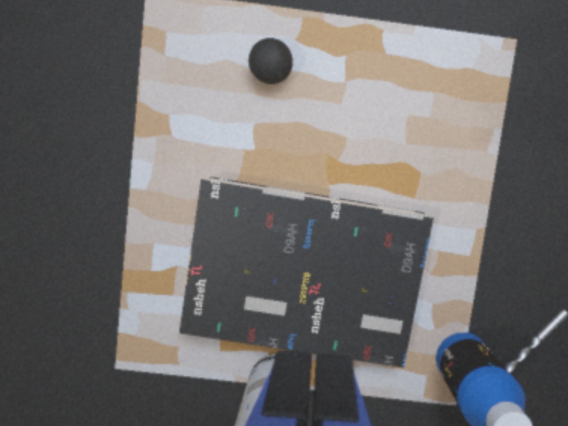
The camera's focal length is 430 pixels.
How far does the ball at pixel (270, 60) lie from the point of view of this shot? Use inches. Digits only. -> 14
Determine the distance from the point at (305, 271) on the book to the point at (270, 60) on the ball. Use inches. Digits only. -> 7.4
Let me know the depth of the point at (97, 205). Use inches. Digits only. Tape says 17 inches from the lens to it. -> 17
